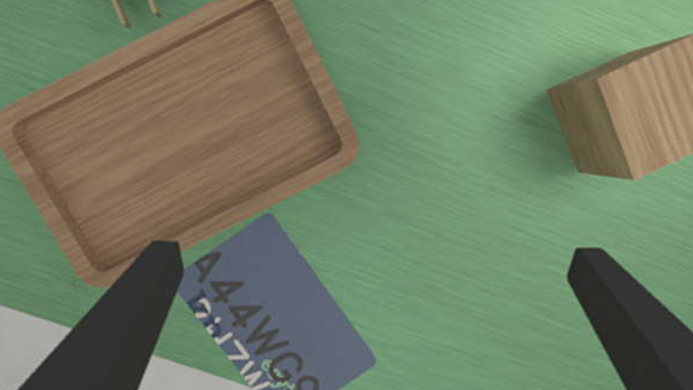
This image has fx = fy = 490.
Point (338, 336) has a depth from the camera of 222 millimeters.
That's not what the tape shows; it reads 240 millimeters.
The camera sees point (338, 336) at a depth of 240 millimeters.
